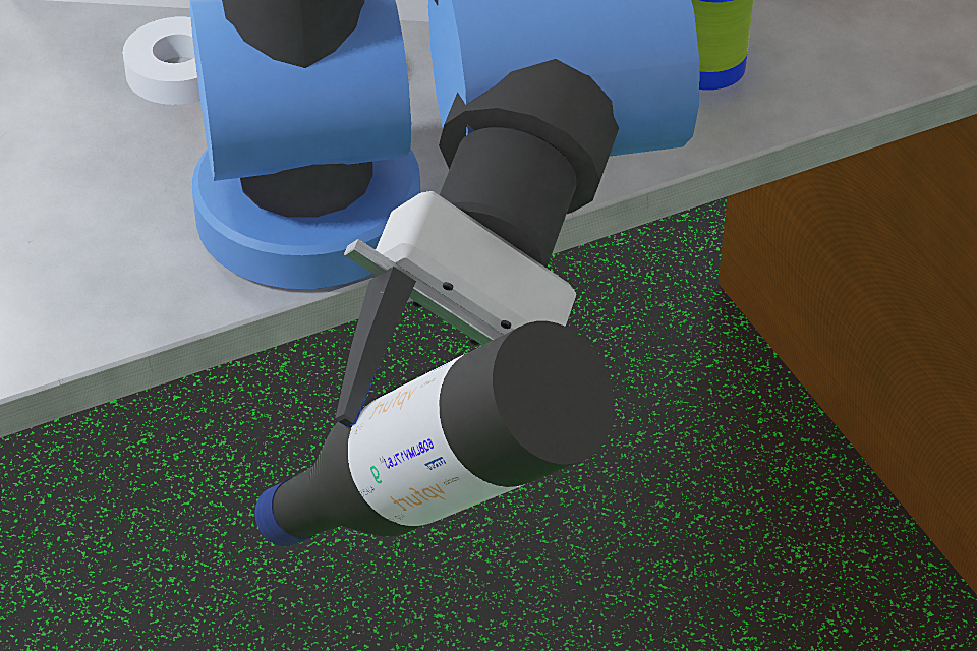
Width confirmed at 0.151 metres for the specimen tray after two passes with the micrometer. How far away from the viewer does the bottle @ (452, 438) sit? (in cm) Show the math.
Physical size ≈ 5.8 cm
Edge pixels: (401, 387), (462, 508)
Size in the image = √((462 - 401)² + (508 - 387)²) = 136 px
Focal length ≈ 2200 px
Distance from the camera = focal length · physical size / size in the image = 2200 · 5.8 / 136 = 93.8 cm
